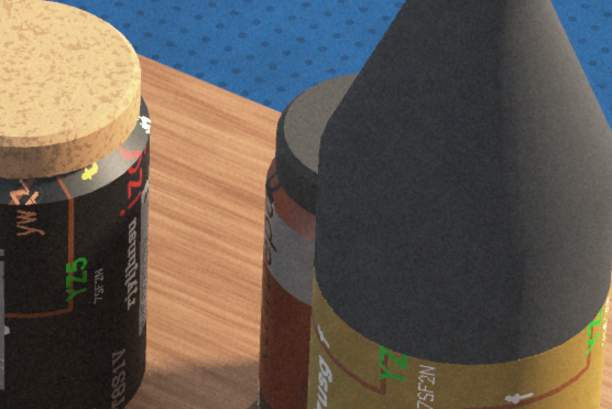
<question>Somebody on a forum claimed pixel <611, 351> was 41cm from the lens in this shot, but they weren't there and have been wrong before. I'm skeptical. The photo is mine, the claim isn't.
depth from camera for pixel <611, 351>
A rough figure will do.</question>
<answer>About 153cm.</answer>
